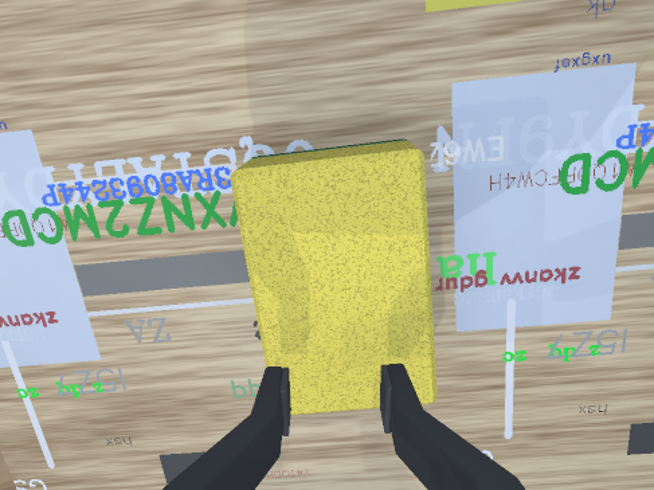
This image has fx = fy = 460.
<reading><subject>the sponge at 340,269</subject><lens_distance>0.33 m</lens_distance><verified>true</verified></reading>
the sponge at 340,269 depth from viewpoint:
0.33 m
